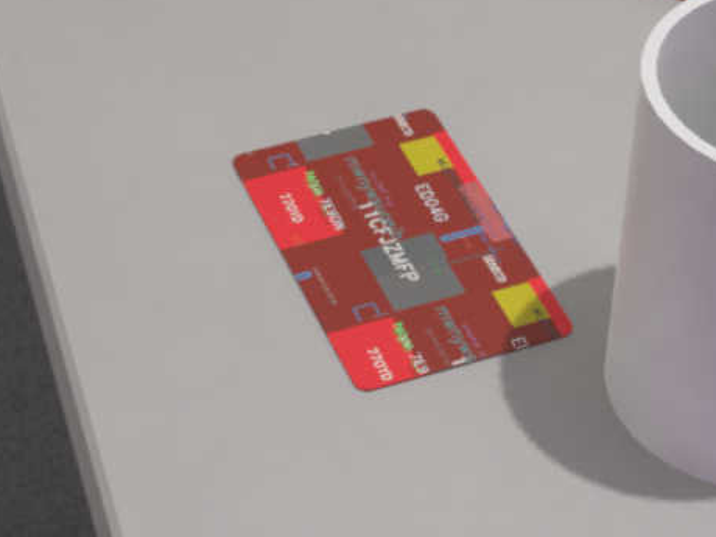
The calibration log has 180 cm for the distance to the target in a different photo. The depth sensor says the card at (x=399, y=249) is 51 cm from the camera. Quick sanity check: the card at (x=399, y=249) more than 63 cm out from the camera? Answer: no
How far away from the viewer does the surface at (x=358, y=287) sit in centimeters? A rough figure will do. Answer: 50 cm
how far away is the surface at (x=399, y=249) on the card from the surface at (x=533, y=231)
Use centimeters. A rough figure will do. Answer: 3 cm
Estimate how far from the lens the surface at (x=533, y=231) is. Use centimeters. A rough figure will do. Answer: 52 cm
